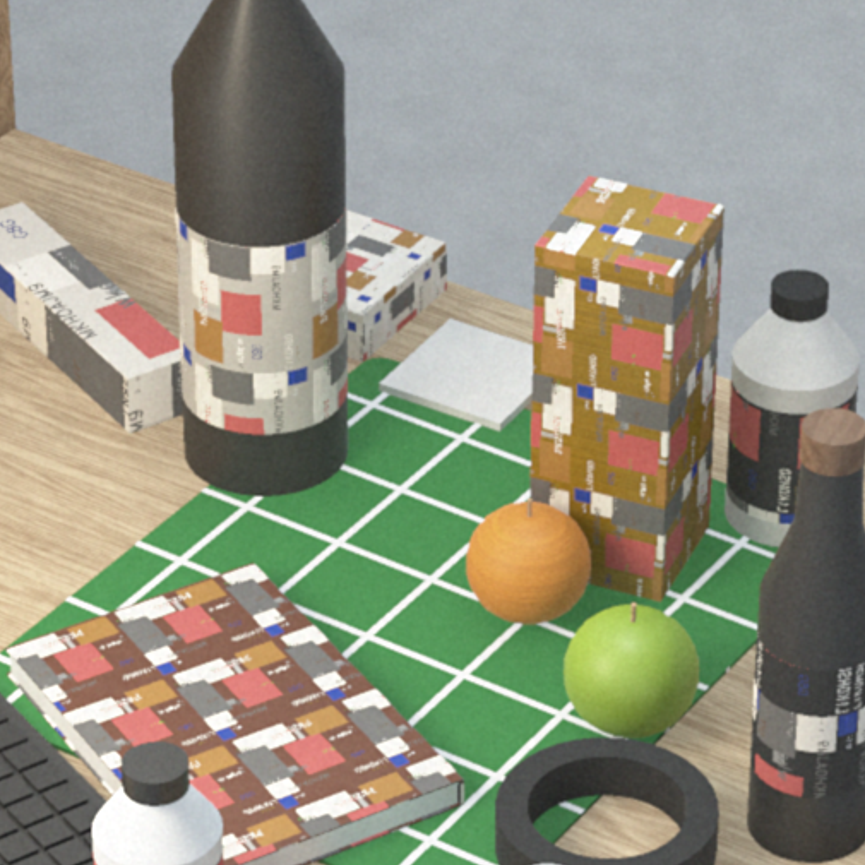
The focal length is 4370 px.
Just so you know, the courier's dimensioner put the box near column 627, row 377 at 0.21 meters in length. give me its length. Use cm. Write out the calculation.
True span ≈ 21.0 cm, as given
So the length is 21.0 cm.
